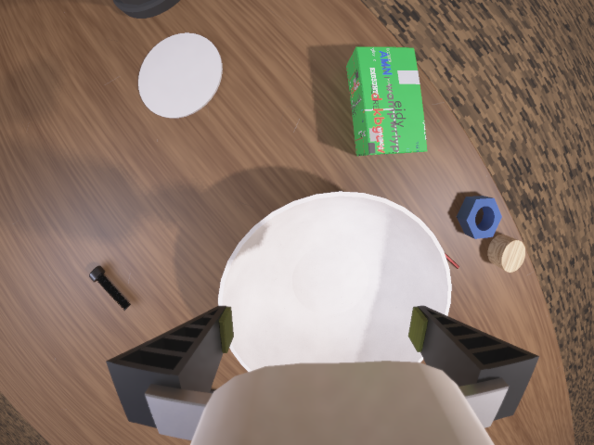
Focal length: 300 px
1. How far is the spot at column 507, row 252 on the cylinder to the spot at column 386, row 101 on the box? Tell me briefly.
7.6 inches or so.
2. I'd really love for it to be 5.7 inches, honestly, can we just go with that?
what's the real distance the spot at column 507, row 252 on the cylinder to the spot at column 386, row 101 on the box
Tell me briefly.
It's about 7.6 inches.
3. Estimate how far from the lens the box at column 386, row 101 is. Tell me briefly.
Maybe 8 inches.
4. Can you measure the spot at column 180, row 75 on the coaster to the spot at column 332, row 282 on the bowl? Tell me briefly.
Around 9.5 inches, point to point.
